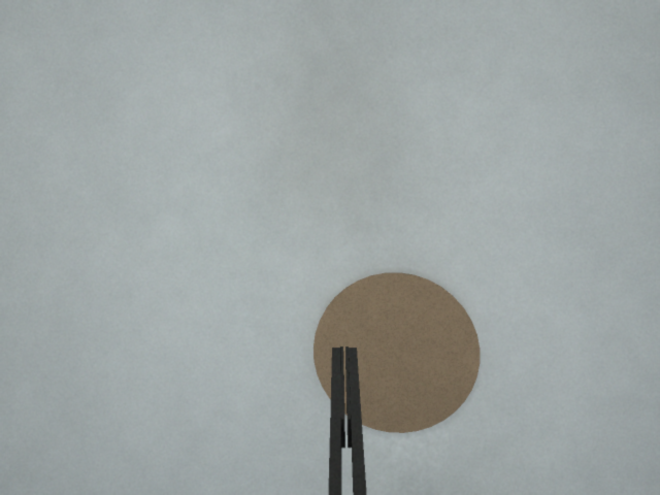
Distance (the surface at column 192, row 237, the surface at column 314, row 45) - 133mm
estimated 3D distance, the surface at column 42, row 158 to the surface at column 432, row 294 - 255mm
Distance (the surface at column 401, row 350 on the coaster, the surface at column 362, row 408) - 44mm
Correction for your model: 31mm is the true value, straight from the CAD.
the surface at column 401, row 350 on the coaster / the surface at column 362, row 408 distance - 31mm
